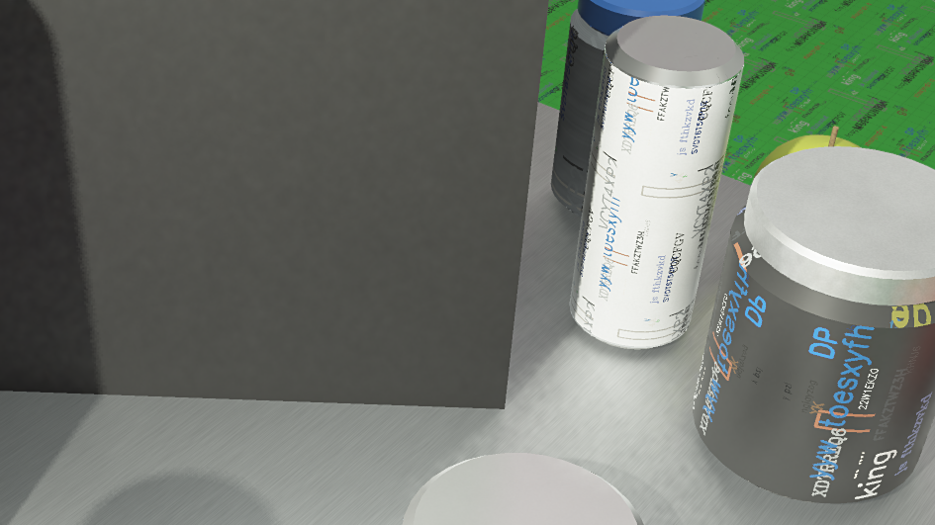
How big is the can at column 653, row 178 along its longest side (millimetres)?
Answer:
139
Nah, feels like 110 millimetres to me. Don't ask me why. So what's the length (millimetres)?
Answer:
139
